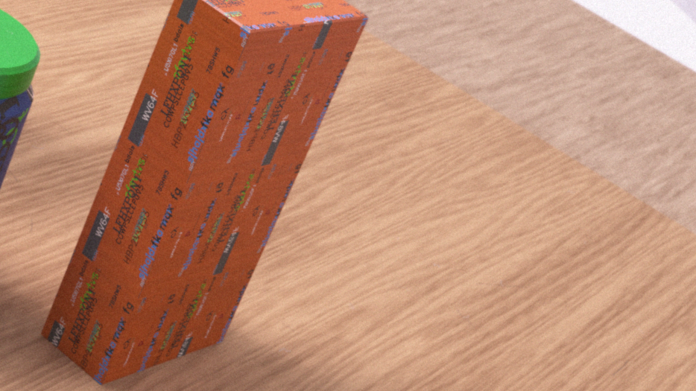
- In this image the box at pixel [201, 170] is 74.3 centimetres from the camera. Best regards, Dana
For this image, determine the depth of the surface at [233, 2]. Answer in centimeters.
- The camera is 73 centimetres from the surface at [233, 2].
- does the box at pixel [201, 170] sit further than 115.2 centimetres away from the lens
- No
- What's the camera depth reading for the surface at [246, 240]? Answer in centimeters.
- It's 81.5 centimetres away.
